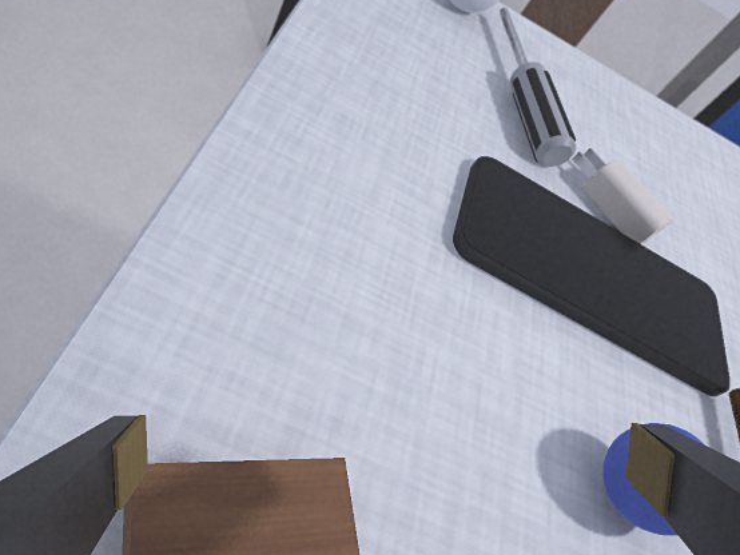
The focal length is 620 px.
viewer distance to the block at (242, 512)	16.3 centimeters
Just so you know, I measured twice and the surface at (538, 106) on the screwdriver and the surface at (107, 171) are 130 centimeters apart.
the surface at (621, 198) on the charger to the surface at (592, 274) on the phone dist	6.6 centimeters
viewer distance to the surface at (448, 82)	38 centimeters
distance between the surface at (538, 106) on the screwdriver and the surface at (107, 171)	130 centimeters
